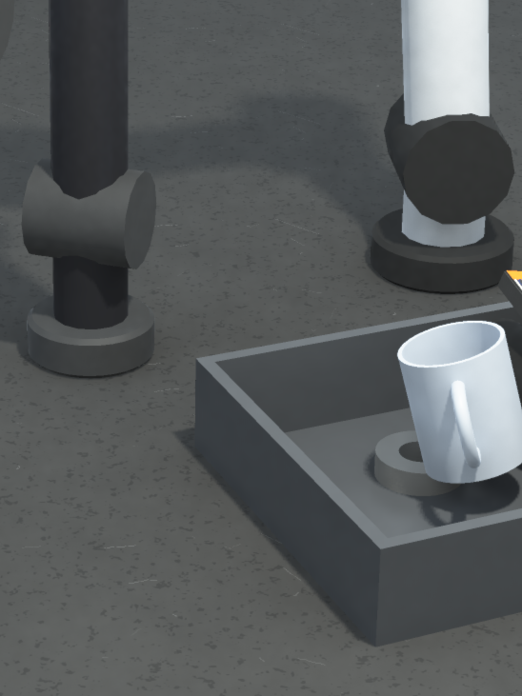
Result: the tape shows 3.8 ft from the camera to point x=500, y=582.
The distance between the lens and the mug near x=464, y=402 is 3.9 ft.
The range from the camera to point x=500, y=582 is 3.8 ft.
